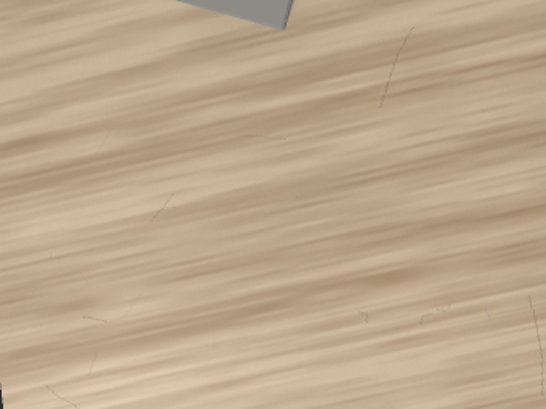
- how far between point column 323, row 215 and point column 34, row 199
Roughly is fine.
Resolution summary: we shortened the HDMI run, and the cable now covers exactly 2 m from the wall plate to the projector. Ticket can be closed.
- 0.1 m
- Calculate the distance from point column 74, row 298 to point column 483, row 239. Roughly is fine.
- 0.15 m
